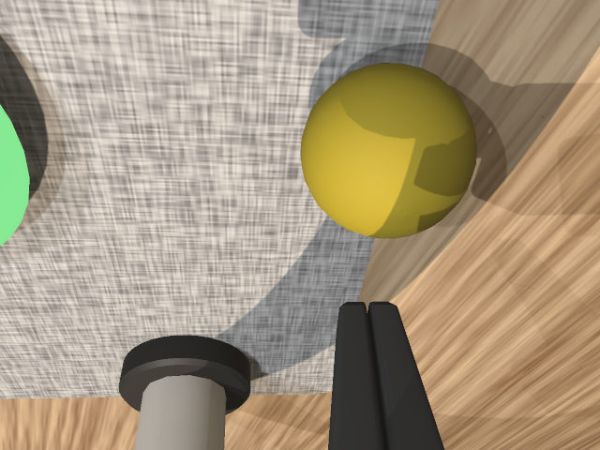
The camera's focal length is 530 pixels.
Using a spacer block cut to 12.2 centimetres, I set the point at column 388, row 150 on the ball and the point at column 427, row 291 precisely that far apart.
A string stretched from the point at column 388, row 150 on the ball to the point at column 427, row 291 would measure 12.2 centimetres.
